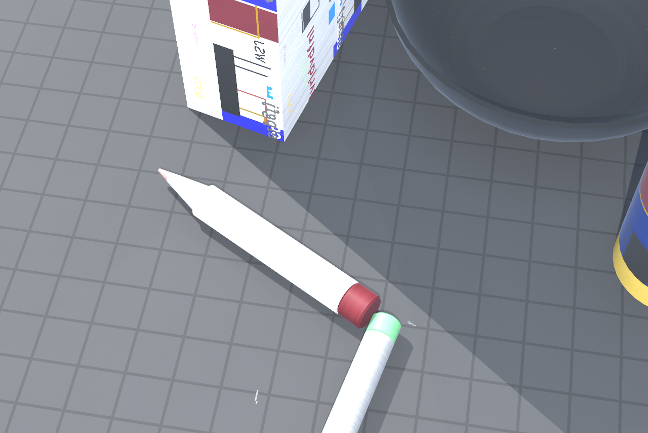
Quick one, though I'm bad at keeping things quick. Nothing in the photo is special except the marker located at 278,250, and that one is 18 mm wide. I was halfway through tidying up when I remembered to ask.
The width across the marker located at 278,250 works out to 18 mm.
